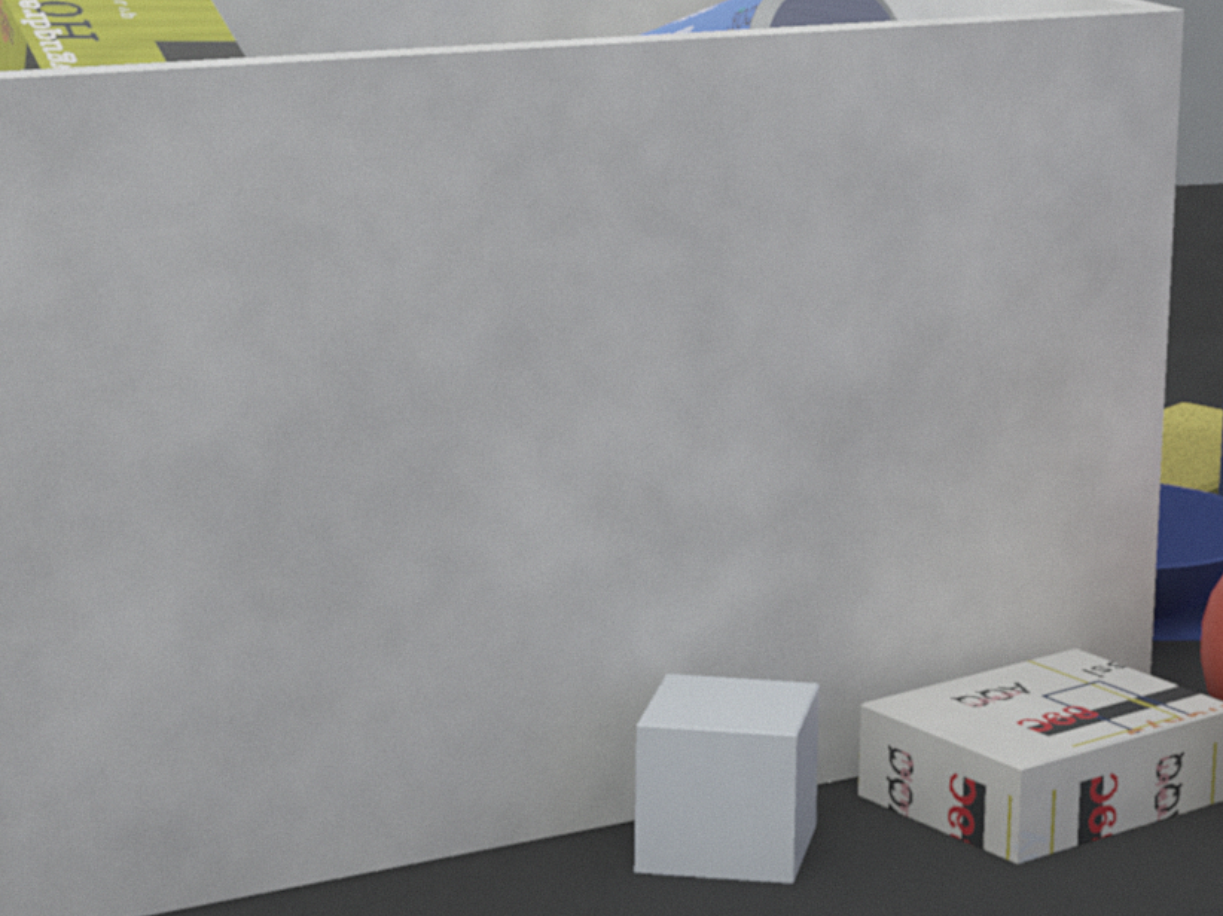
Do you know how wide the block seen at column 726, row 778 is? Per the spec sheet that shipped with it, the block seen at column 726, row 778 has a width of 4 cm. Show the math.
Physical size = 4.0 cm (from the question)
So the width is 4.0 cm.
